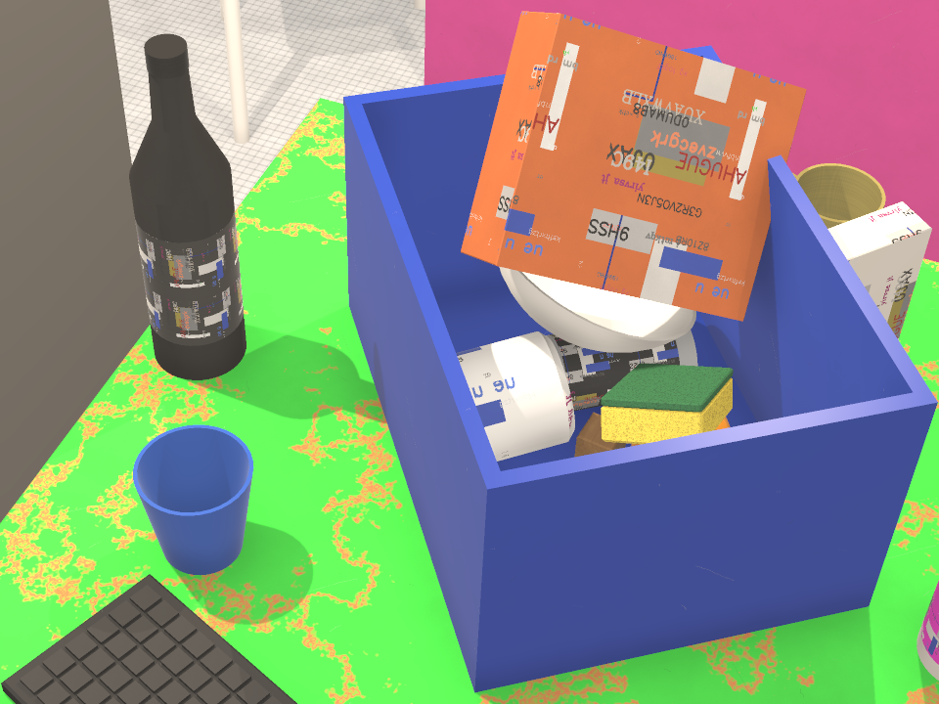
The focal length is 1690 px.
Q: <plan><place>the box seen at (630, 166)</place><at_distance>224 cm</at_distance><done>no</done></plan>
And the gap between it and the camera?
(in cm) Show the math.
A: True span ≈ 21.8 cm
Opposite edges: (491, 130), (769, 201)
Apparent span = √((769 - 491)² + (201 - 130)²) = 287 px
Depth = focal length · true span / apparent span = 1690 · 21.8 / 287 = 128.4 cm
